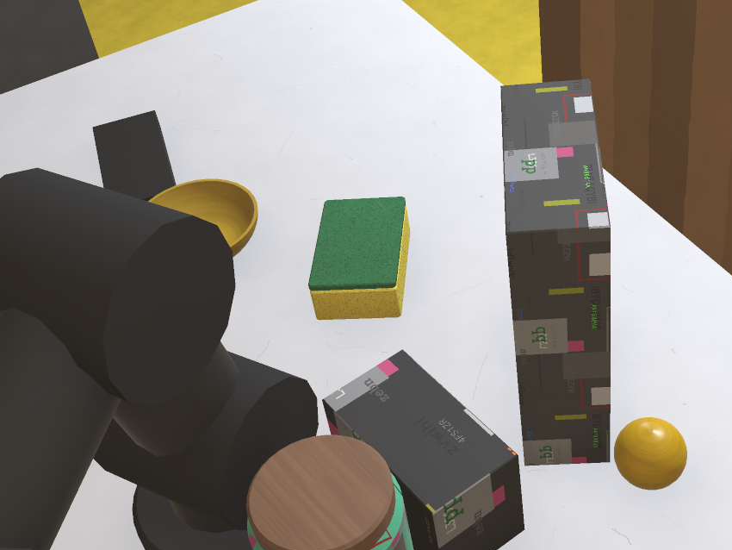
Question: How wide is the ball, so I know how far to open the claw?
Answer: 1.8 inches

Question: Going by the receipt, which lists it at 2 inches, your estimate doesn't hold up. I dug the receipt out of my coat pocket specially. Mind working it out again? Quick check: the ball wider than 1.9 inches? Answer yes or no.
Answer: yes

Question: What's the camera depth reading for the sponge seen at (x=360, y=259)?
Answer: 39 inches

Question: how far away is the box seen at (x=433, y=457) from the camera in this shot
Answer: 30.1 inches

